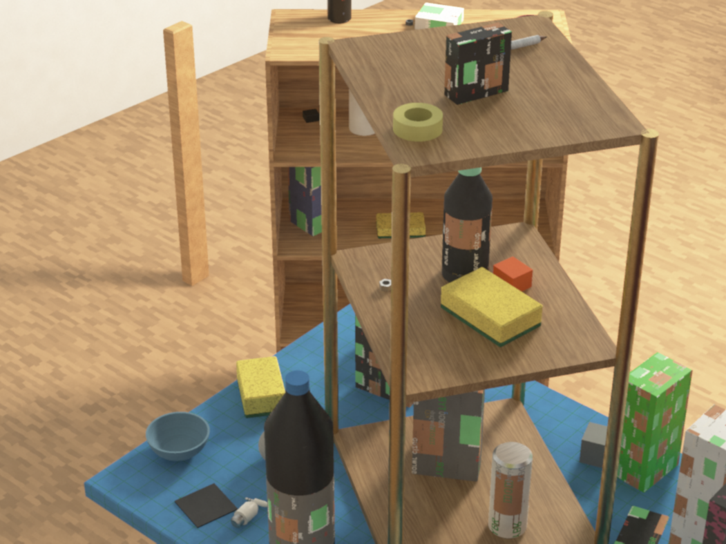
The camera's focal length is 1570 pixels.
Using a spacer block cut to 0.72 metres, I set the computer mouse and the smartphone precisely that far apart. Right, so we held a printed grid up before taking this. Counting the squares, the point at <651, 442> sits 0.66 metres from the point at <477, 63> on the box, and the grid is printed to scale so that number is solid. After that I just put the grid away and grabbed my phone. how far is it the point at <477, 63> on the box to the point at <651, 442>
Straight-line distance, the point at <477, 63> on the box to the point at <651, 442>: 0.66 metres.
